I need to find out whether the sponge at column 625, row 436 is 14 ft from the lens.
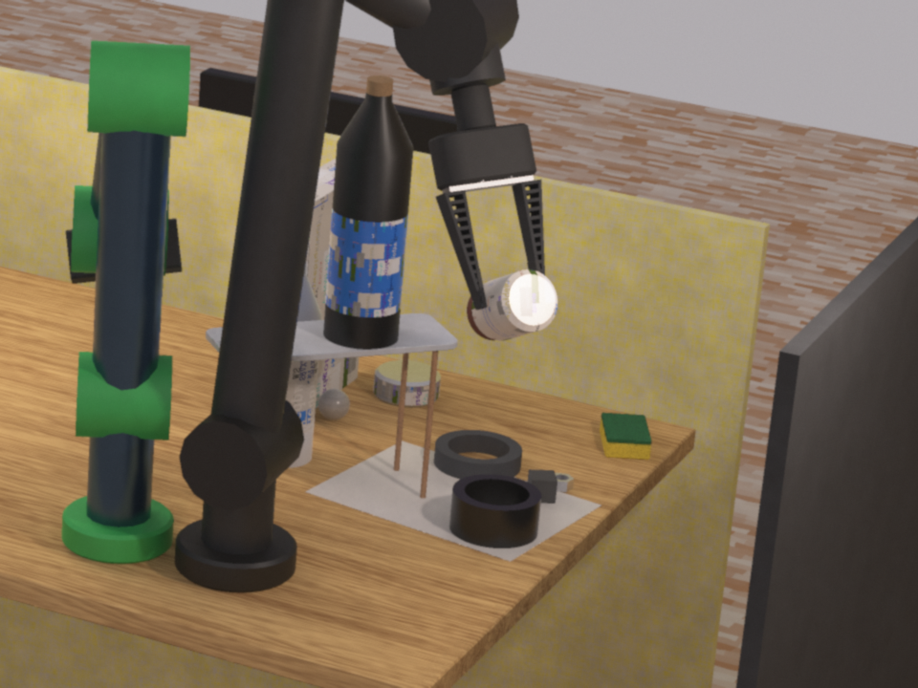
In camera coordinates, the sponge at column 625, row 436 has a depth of 12 ft.
